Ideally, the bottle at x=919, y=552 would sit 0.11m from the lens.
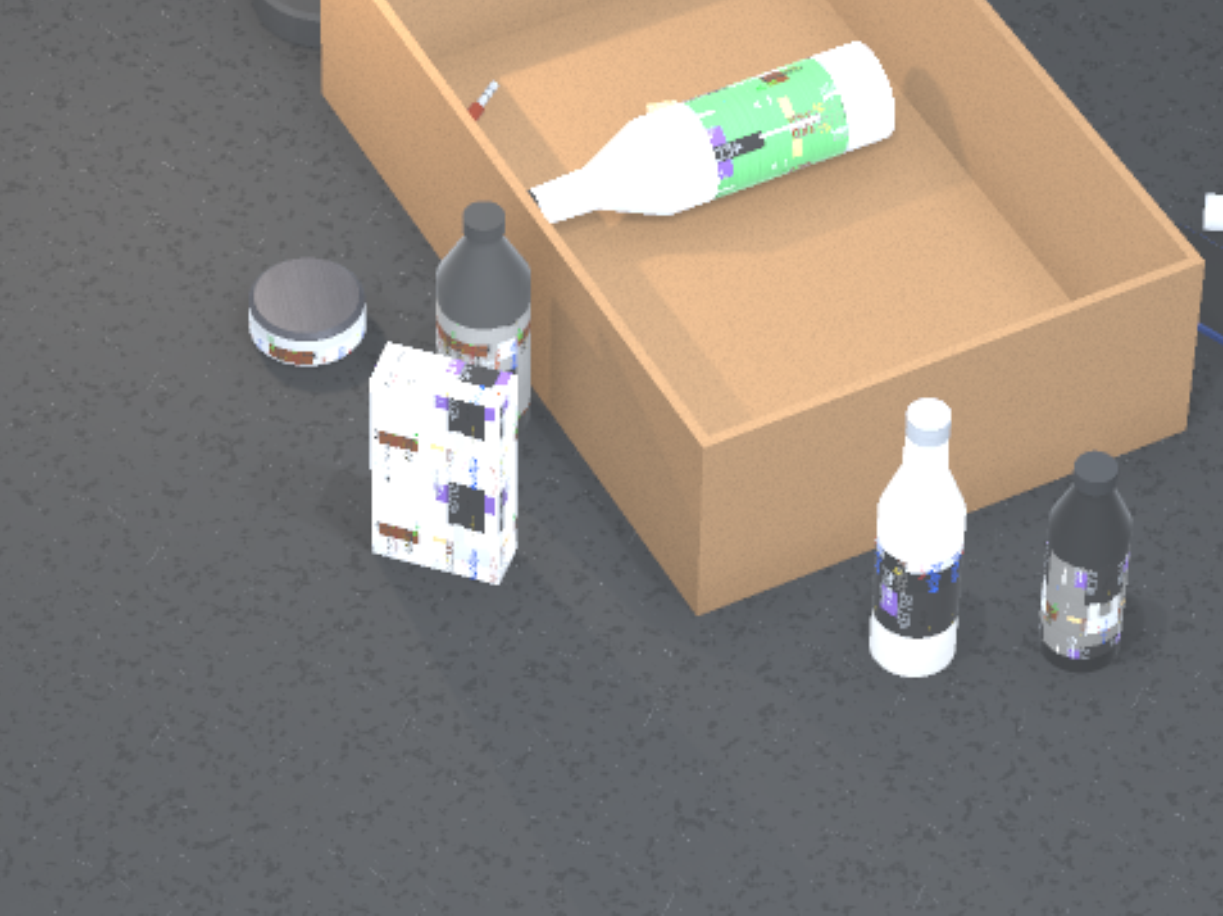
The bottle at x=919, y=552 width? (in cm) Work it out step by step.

Distance ≈ 429.5 cm
Endpoints: (879, 534), (963, 540)
Apparent size = √((963 - 879)² + (540 - 534)²) = 84 px
Focal length ≈ 6320 px
Actual size = distance × apparent size / focal length = 429.5 × 84 / 6320 = 5.7 cm
